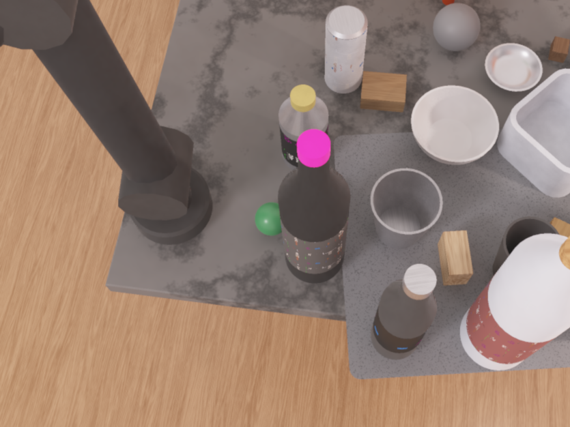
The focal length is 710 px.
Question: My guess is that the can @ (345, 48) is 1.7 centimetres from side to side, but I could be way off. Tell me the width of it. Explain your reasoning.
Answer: Distance ≈ 92.0 cm
Endpoints: (325, 49), (364, 50)
Size in pixels = √((364 − 325)² + (50 − 49)²) = 39 px
Physical size = distance × size in pixels ÷ focal length = 92.0 × 39 ÷ 710 = 5.1 cm
